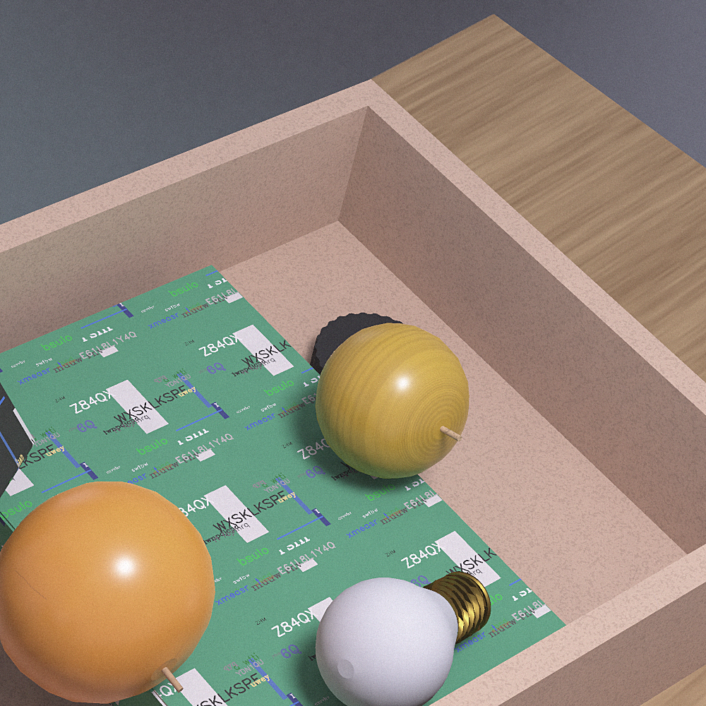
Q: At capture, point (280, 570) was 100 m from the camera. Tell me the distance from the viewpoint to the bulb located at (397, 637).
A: Approx. 95.6 cm
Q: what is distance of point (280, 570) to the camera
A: I think there's been a mix-up: it looks like 103.5 cm, not 100 m.
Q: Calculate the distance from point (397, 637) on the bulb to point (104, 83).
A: Approx. 134.5 cm
